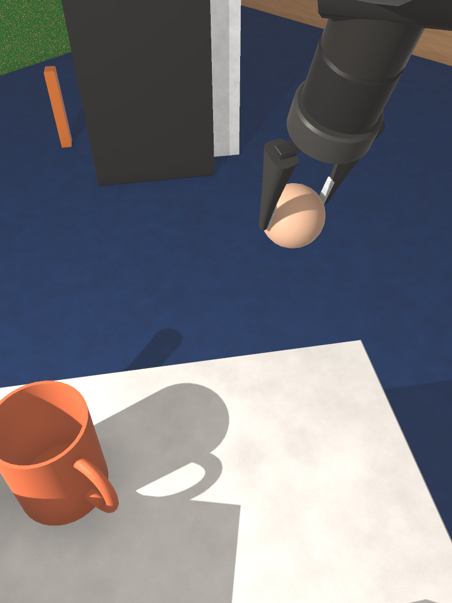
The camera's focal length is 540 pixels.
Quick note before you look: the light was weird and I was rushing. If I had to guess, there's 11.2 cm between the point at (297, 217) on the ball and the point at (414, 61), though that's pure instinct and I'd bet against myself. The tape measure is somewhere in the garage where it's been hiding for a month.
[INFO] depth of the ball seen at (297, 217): 52.8 cm
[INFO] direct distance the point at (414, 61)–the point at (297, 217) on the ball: 306.7 cm
